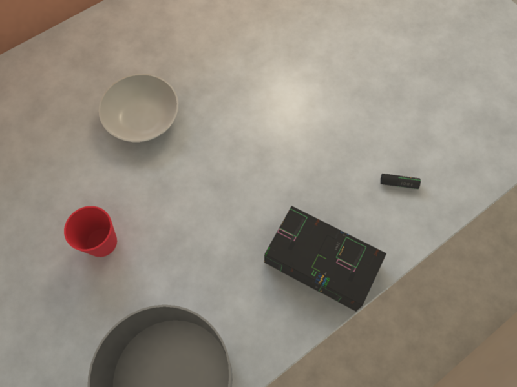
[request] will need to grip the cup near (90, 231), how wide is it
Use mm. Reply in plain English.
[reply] Something like 86 millimeters.
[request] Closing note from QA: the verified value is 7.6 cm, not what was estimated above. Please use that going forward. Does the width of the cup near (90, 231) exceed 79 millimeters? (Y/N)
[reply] N
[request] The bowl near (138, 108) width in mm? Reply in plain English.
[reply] 133 millimeters wide.
